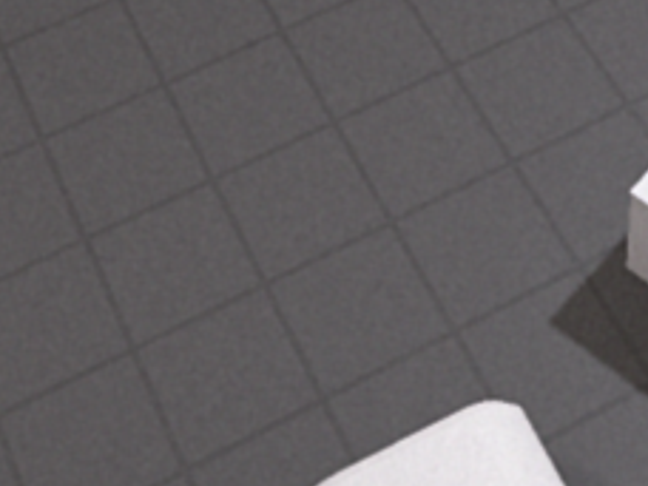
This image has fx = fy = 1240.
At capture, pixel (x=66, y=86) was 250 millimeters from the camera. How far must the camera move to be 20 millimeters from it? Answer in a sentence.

That would be 230 millimeters.

